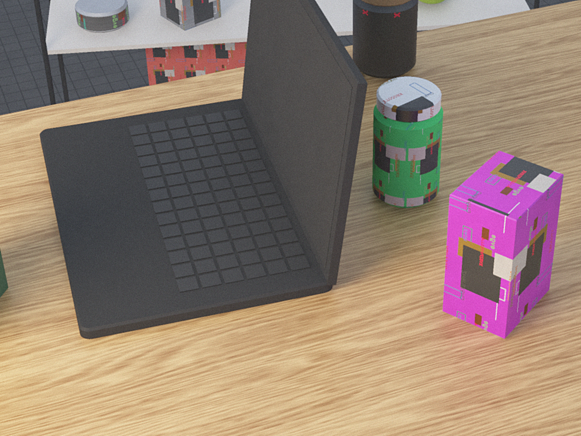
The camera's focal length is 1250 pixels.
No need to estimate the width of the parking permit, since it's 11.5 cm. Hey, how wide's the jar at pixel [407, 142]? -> 6 cm.
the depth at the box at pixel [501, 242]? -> 94.9 cm.
